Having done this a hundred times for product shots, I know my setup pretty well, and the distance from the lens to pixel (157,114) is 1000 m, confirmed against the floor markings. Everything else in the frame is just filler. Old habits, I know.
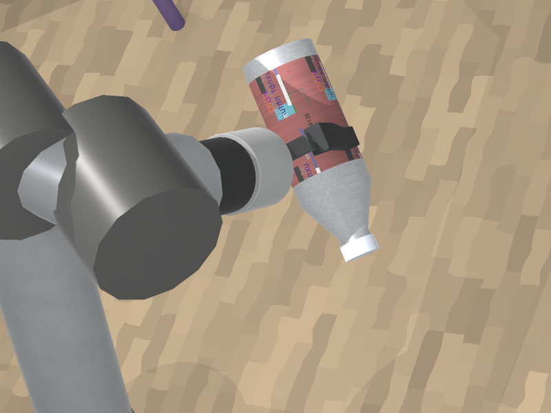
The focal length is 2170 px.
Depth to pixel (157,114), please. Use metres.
It looks closer to 3.57 m, so I'd double-check that 1000 m.
